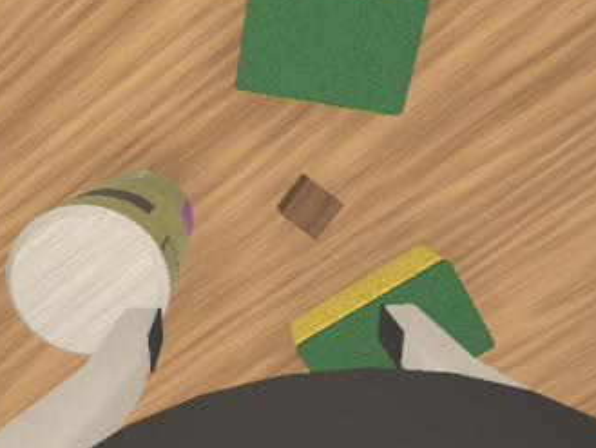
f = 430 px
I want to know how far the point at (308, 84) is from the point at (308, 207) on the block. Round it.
Roughly 7 cm
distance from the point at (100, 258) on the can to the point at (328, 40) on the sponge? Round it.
Roughly 17 cm
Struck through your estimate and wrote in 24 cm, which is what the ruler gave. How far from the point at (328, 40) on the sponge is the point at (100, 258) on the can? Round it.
24 cm
